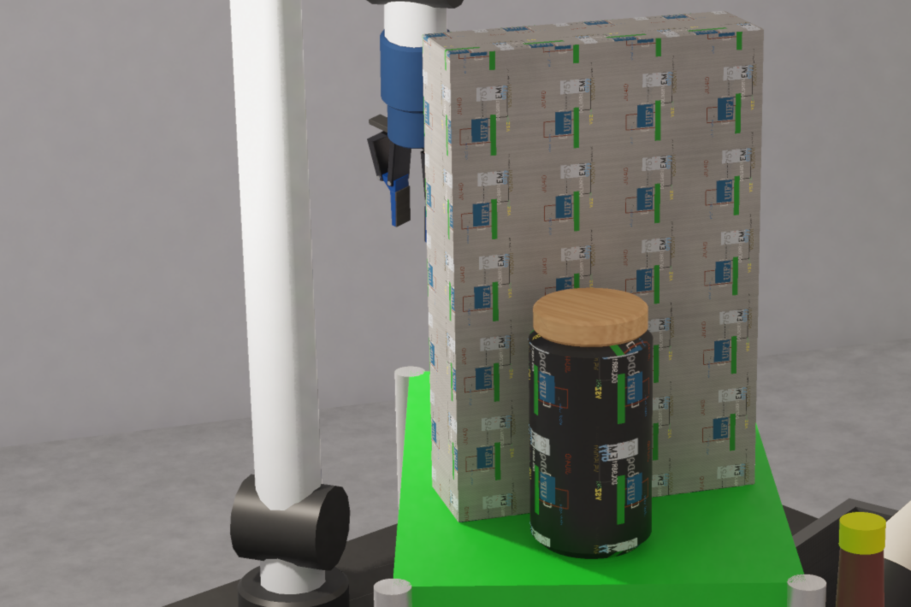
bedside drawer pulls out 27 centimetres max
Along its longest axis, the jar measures 16 centimetres.
